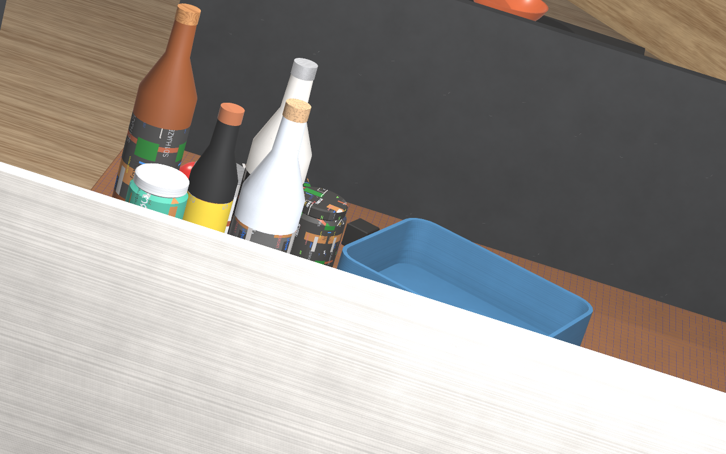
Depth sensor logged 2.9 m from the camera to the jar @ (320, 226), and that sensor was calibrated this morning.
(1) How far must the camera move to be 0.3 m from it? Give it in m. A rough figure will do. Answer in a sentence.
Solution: That comes to 2.6 m.
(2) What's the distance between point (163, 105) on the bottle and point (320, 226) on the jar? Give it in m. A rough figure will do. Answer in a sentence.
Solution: It comes to 0.3 m.
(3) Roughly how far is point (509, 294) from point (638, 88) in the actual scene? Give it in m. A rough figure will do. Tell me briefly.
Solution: Straight line: 0.5 m.
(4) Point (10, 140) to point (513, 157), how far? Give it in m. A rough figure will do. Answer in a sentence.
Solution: I get 2 m.
